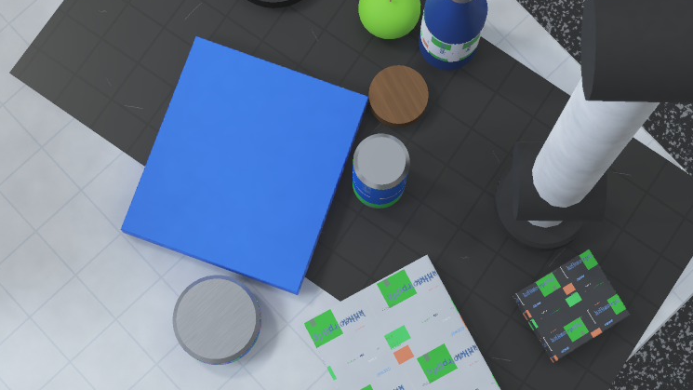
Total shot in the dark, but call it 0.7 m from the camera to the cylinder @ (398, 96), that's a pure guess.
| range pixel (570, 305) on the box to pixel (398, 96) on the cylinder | 0.3 m. |
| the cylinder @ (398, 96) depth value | 1.8 m. |
